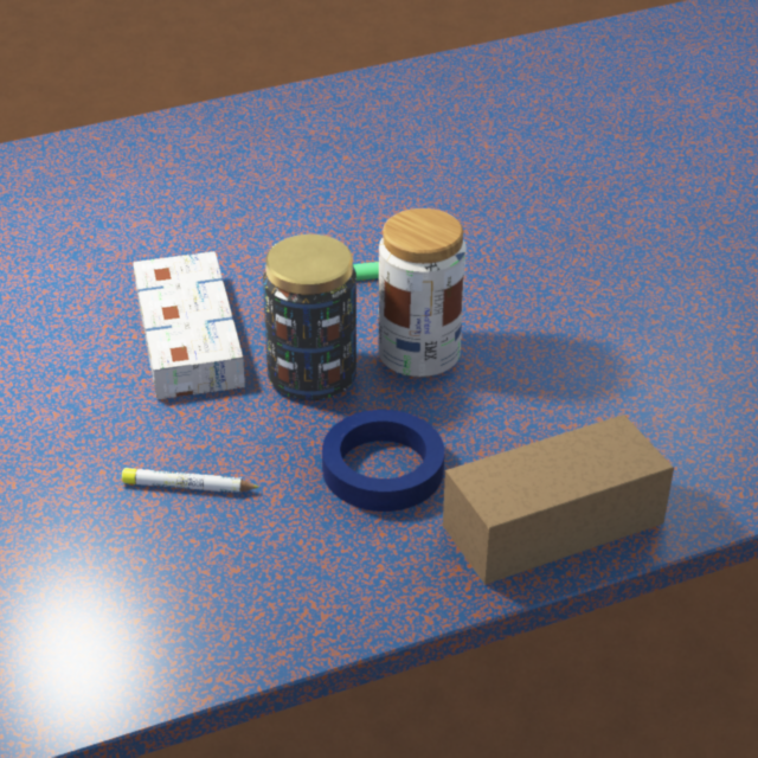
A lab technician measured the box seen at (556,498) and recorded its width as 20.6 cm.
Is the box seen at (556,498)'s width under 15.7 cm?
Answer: No
